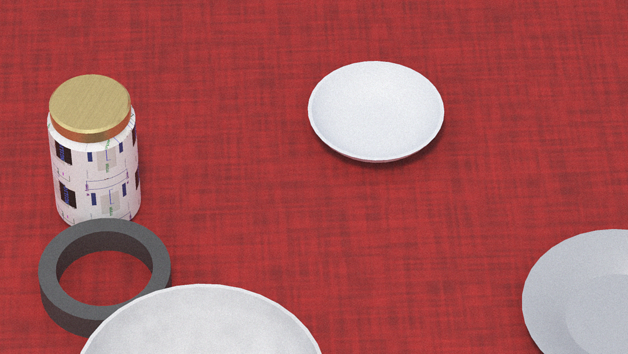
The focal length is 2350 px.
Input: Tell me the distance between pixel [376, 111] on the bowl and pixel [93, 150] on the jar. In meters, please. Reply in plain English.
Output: Somewhere around 0.28m.
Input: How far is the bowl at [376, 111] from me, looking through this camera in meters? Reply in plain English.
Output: It's 1.98m away.
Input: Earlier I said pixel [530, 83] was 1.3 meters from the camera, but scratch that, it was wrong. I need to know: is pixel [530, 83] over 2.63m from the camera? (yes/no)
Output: No
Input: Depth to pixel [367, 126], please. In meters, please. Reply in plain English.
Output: Somewhere near 1.97m.
